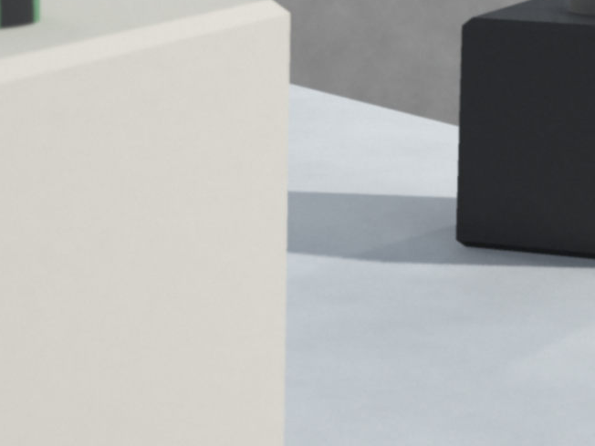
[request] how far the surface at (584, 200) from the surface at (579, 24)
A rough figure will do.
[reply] That's roughly 4 cm.
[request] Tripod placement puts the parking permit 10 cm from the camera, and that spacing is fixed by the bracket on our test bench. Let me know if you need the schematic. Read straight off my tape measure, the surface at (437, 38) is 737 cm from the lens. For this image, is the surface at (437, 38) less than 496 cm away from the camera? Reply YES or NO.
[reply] NO.
